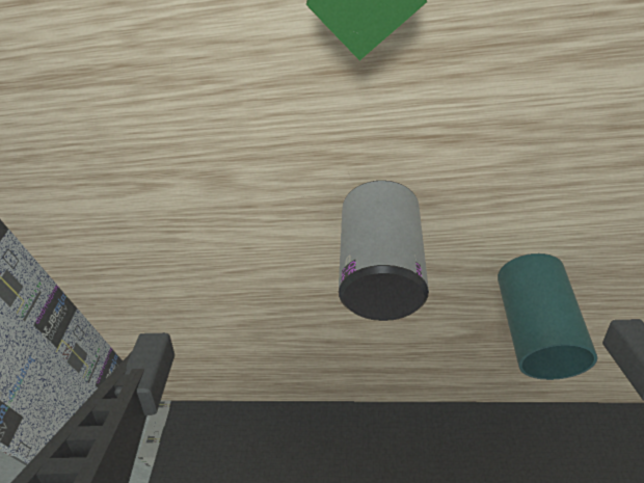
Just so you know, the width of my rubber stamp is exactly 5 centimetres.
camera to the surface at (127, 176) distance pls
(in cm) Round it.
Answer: 46 centimetres
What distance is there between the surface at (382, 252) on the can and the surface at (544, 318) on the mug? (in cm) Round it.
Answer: 19 centimetres
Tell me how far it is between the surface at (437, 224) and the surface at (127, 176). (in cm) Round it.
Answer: 31 centimetres
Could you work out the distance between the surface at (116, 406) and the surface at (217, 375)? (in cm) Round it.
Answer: 70 centimetres
